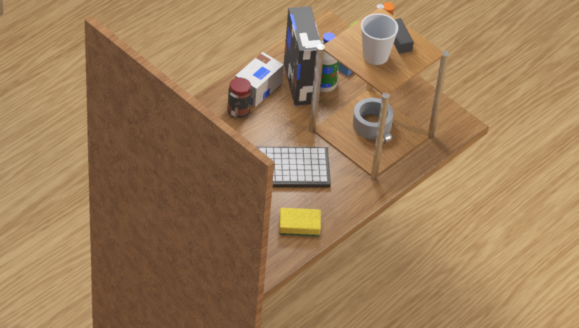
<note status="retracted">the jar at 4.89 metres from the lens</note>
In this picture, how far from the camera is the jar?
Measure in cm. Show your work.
Actual span ≈ 5.8 cm
Edge pixels: (228, 97), (251, 98)
Apparent span = √((251 − 228)² + (98 − 97)²) = 23 px
Focal length ≈ 1890 px
Depth = focal length × actual span ÷ apparent span = 1890 × 5.8 ÷ 23 = 476.6 cm
